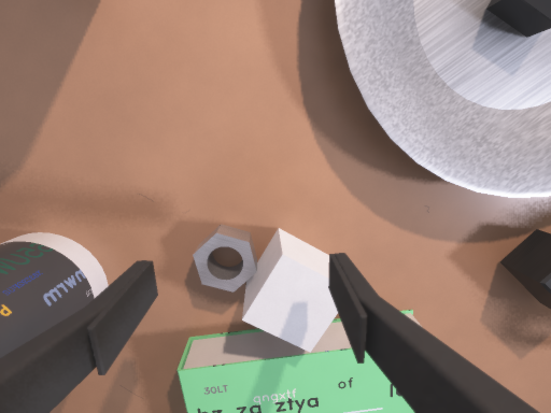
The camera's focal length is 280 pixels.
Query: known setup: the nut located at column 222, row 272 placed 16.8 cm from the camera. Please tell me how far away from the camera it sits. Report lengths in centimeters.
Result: 16.8 cm.
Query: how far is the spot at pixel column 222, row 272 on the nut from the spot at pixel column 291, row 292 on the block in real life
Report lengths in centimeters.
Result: 5 cm.
